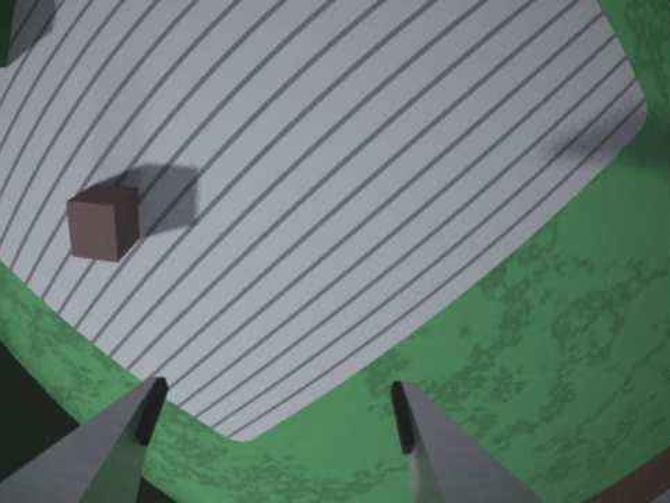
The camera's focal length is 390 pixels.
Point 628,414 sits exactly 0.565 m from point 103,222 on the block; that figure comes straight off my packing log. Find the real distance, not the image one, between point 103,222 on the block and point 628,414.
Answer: 0.565 m.
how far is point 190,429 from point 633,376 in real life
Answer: Approximately 0.457 m.
